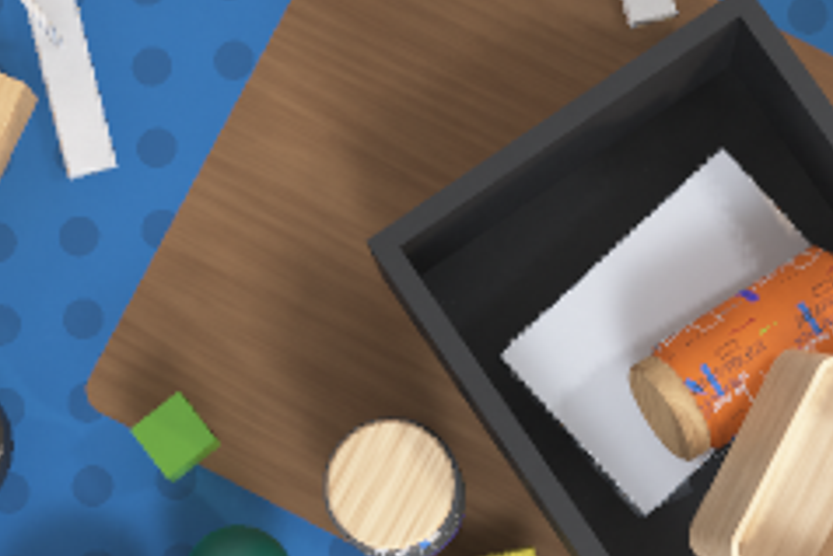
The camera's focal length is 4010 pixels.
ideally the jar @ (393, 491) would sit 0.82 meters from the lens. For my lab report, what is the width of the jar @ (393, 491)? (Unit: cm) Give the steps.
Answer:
Distance: about 227.2 cm
Edge pixels: (343, 439), (447, 543)
Span in pixels = sqrt((447 - 343)^2 + (543 - 439)^2) = 147 px
True span = distance * span in pixels / focal length = 227.2 * 147 / 4010 = 8.3 cm
